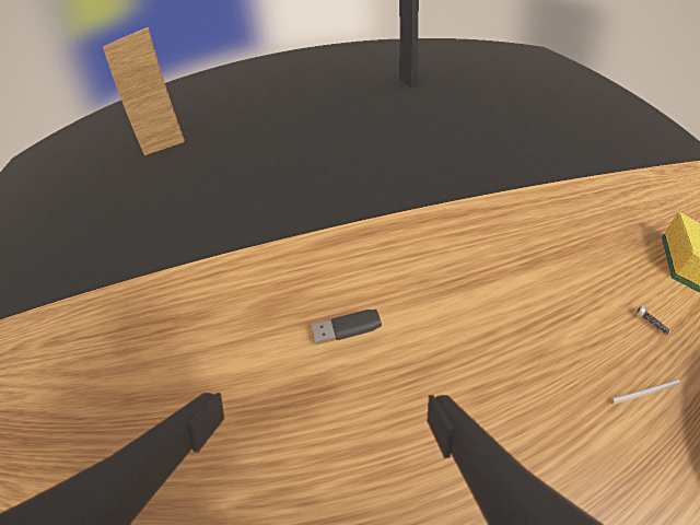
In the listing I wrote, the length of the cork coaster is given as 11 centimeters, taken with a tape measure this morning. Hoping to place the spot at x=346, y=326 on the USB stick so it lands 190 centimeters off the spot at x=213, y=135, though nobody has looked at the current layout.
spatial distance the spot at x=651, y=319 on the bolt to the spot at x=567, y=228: 11 centimeters
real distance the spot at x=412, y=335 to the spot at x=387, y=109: 212 centimeters
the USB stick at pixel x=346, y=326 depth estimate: 18 centimeters
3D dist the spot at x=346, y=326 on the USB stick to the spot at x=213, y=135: 220 centimeters
